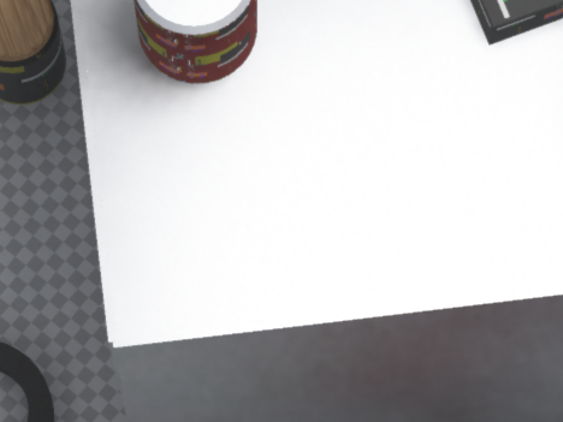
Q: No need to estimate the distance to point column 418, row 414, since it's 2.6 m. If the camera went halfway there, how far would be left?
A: 1.3 m
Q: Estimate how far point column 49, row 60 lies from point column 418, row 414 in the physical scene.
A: 0.44 m
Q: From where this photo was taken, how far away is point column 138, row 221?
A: 2.23 m
